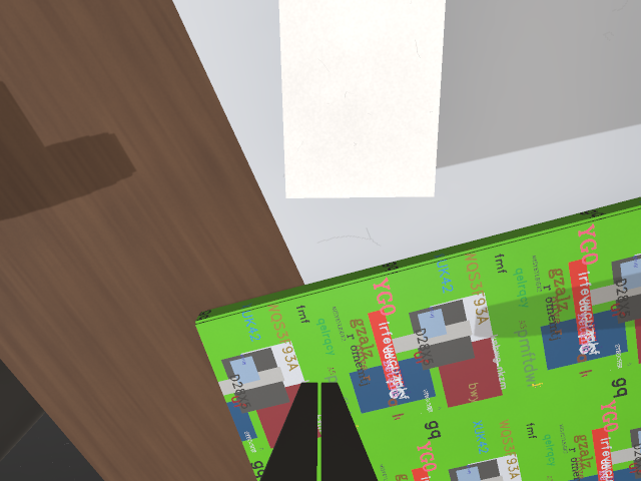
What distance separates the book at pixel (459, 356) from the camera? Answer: roughly 0.177 m
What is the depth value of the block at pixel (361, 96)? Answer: roughly 0.119 m
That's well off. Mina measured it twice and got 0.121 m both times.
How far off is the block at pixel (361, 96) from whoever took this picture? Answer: 0.121 m
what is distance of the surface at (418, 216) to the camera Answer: roughly 0.173 m
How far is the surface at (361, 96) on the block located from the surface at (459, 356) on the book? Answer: roughly 0.112 m
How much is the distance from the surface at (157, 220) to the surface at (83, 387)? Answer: roughly 0.085 m
